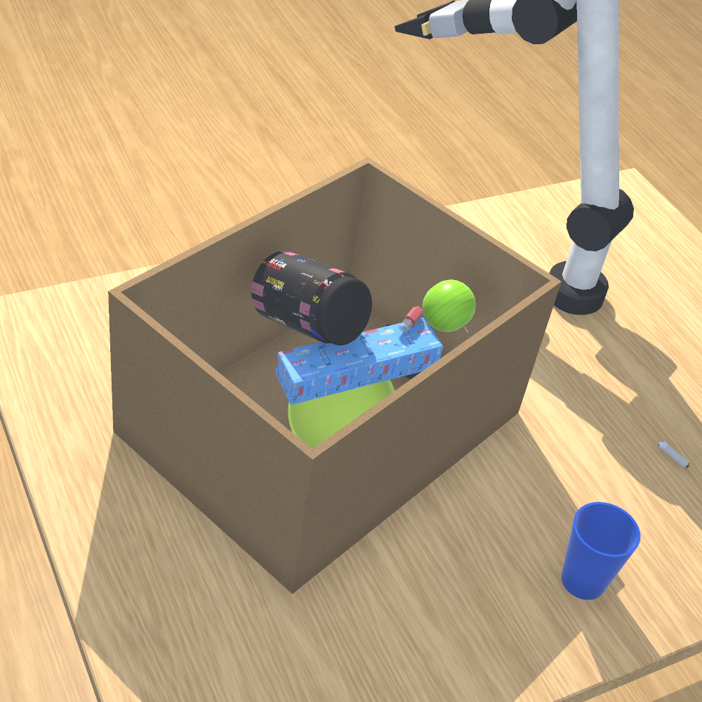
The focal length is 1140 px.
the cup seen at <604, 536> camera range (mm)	1245
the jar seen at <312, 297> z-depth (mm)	1242
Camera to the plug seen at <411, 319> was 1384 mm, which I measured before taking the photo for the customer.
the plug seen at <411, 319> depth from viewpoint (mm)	1384
